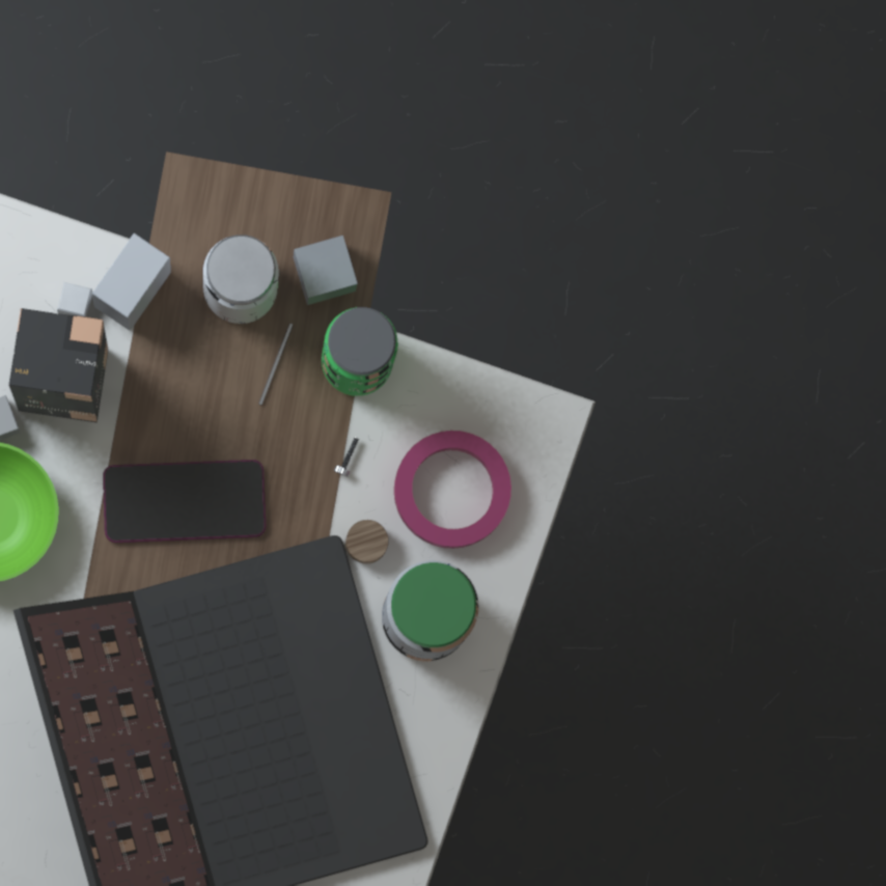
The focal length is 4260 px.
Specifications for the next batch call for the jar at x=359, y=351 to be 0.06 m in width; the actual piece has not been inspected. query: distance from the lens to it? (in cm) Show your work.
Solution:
Real size ≈ 6.6 cm
Endpoints: (323, 344), (395, 358)
Size in the image = √((395 − 323)² + (358 − 344)²) = 73 px
Distance from the camera = focal length × real size ÷ size in the image = 4260 × 6.6 ÷ 73 = 385.2 cm
